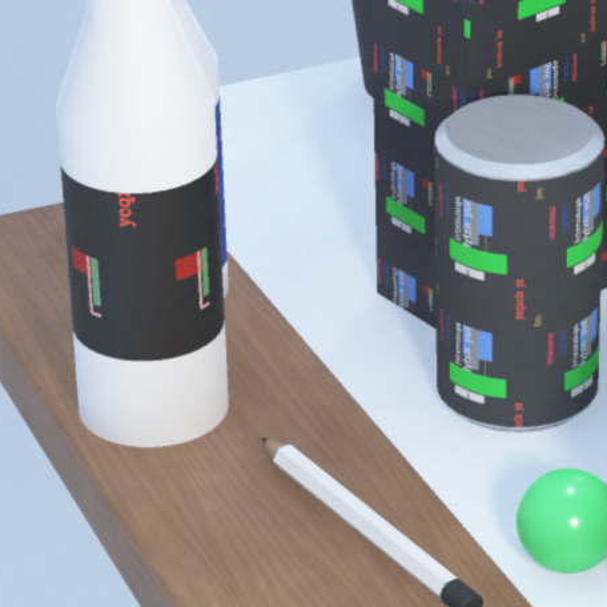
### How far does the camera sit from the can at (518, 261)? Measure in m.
It's roughly 1.3 meters from the lens.

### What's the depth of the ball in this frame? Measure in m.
Its depth is about 1.24 meters.

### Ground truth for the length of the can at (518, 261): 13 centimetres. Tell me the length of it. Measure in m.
0.13 meters, as you mentioned.

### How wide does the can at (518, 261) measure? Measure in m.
0.06 meters wide.

